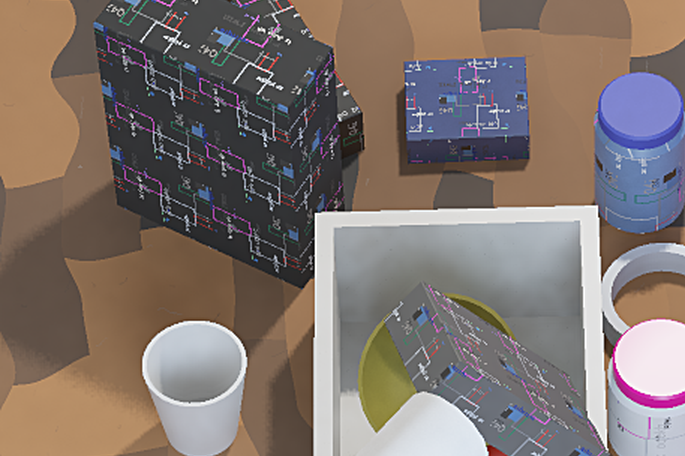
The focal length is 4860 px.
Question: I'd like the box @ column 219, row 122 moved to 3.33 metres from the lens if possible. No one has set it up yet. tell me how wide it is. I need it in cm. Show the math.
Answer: Depth ~ 348.0 cm
Opposite edges: (99, 69), (342, 179)
Apparent size = sqrt((342 - 99)**2 + (179 - 69)**2) = 267 px
Real size = depth * apparent size / focal length = 348.0 * 267 / 4860 = 19.1 cm
